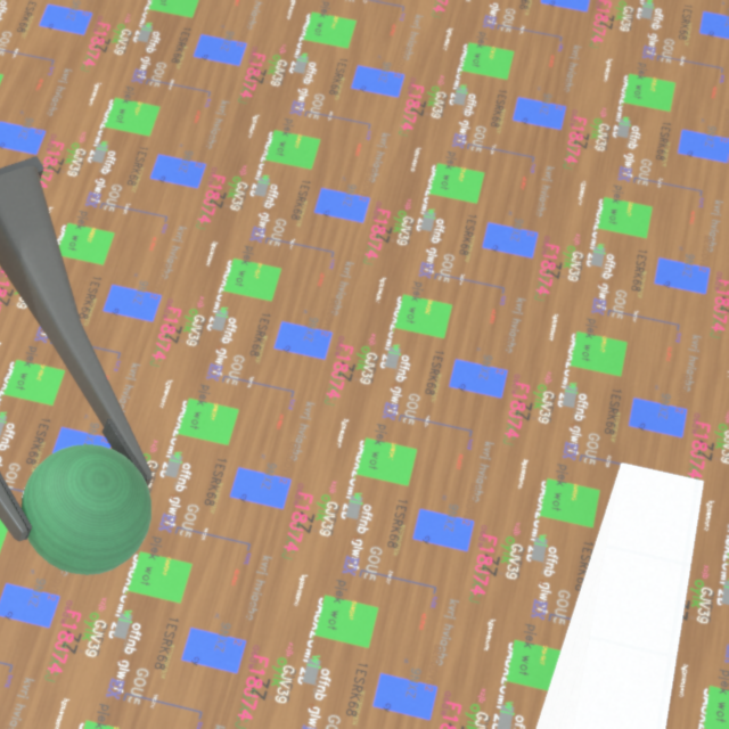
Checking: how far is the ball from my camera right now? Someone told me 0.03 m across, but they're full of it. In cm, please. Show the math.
Physical span ≈ 3.8 cm
Edge pixels: (23, 509), (150, 509)
Apparent span = 150 - 23 = 127 px
Focal length ≈ 2140 px
Depth = focal length · physical span / apparent span = 2140 · 3.8 / 127 = 64.0 cm
